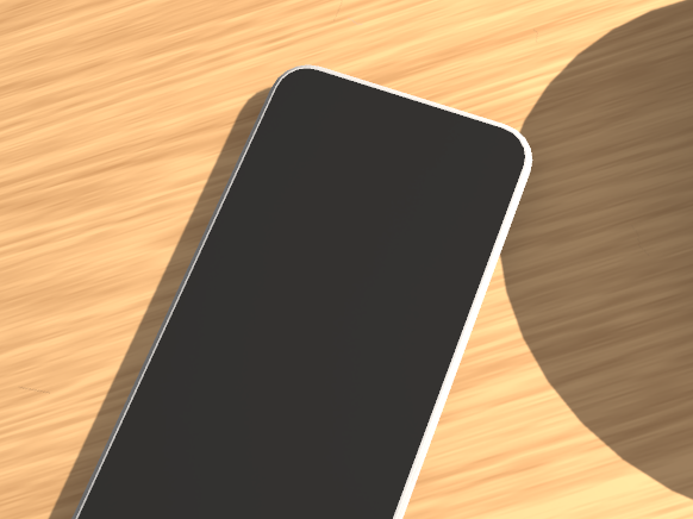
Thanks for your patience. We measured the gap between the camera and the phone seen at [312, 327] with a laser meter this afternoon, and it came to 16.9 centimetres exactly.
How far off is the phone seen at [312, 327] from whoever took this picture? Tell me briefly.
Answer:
Based on your figure, 16.9 centimetres.
